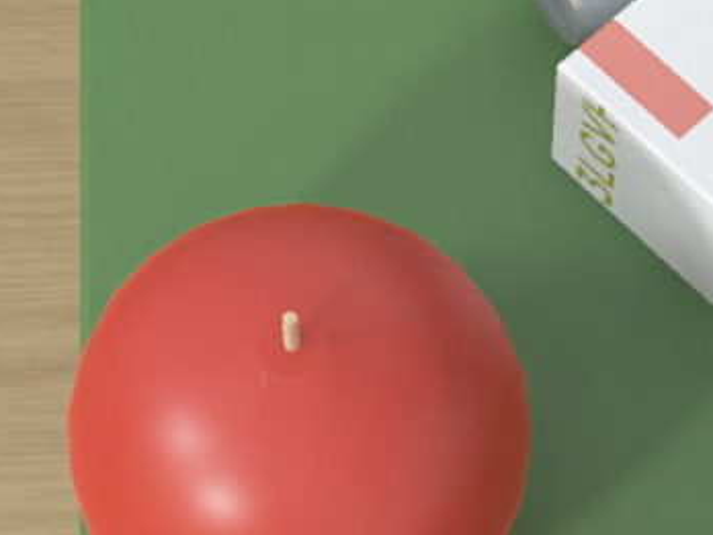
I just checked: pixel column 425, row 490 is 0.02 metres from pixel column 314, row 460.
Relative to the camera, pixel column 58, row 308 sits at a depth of 1.437 metres.
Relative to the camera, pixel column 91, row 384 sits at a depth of 0.634 metres.
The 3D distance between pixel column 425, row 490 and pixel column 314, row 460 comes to 0.02 metres.
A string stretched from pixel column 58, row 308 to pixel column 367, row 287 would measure 0.821 metres.
